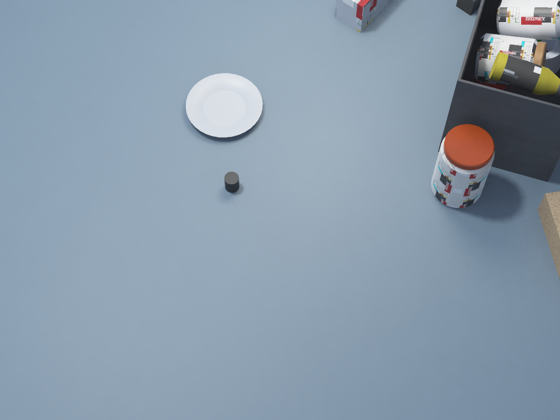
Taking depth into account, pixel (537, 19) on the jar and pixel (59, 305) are 0.94 m apart.
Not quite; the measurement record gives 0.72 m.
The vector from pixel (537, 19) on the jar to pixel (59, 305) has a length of 0.72 m.
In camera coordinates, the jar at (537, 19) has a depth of 1.34 m.
